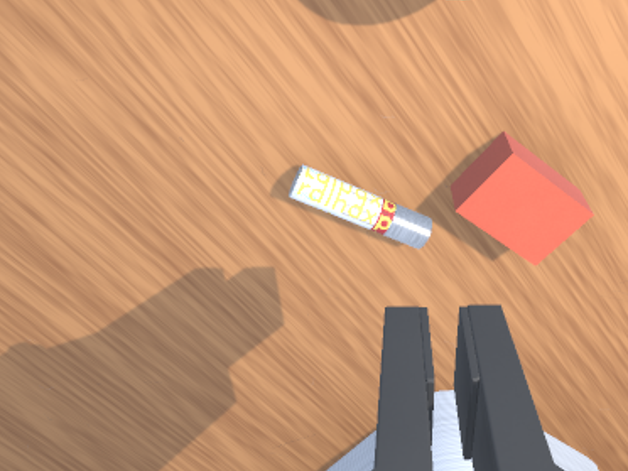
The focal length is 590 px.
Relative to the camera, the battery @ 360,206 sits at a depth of 17 centimeters.
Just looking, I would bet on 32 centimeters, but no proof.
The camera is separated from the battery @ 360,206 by 17 centimeters.
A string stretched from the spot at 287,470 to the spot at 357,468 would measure 4 centimeters.
